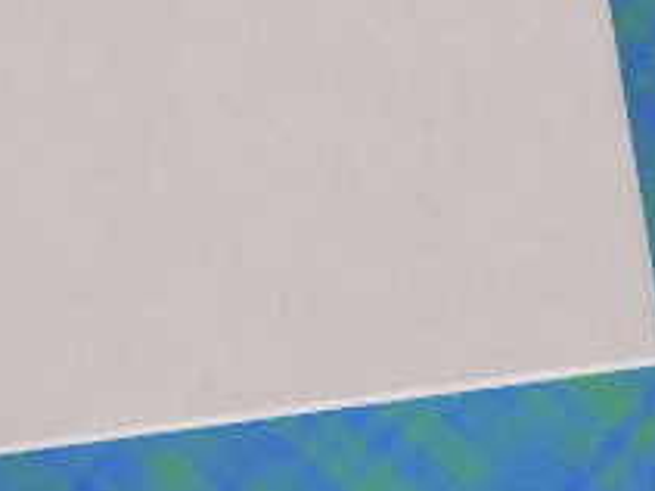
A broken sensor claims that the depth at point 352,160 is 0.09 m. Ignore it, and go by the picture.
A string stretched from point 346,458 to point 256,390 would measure 0.08 m.
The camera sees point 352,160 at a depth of 0.199 m.
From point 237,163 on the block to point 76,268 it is 0.021 m.
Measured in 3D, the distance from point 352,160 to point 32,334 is 0.039 m.
